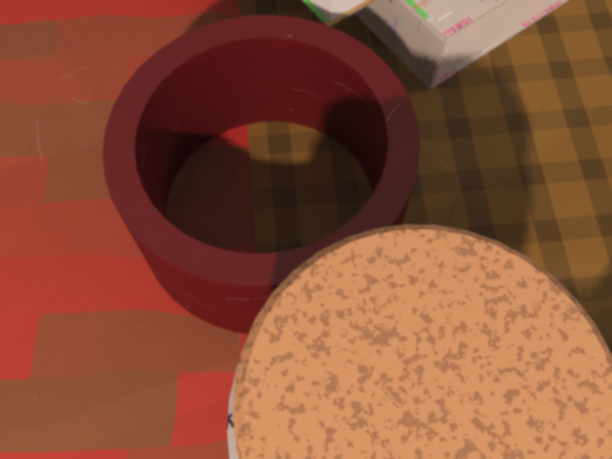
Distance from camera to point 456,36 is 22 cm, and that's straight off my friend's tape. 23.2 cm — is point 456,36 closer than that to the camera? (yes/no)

Yes.

